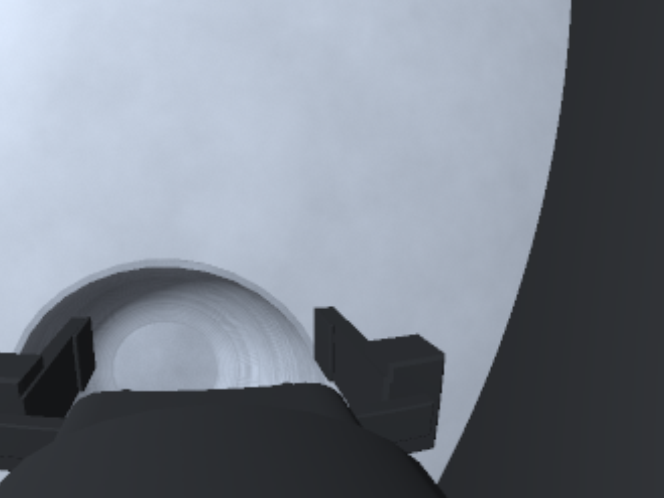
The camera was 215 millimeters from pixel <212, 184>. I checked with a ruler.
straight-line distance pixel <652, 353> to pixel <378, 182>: 371 millimeters.
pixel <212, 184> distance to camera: 215 millimeters.
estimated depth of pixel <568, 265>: 550 millimeters.
